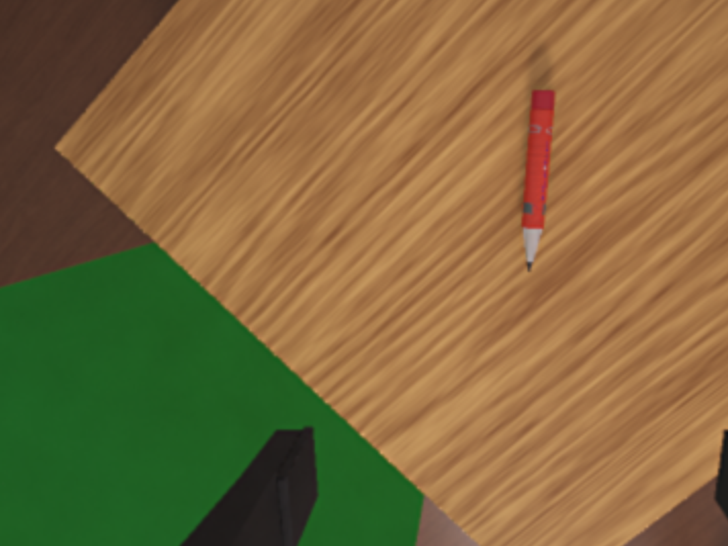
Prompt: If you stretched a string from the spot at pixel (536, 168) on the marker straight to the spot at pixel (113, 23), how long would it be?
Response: about 117.5 cm

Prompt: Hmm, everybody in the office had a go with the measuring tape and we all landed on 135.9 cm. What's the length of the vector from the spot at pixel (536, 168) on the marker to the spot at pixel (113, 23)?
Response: 135.9 cm

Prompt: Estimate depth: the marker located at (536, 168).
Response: about 41.7 cm

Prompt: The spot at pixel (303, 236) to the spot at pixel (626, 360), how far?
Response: about 35 cm

